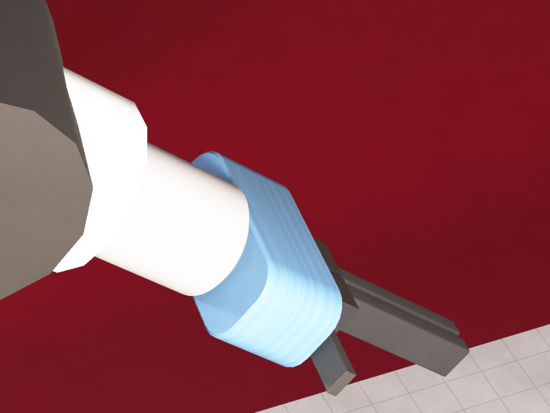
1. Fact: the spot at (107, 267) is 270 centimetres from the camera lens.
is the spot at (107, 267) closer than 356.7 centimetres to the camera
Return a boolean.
True
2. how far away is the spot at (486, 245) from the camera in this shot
It's 274.5 centimetres away.
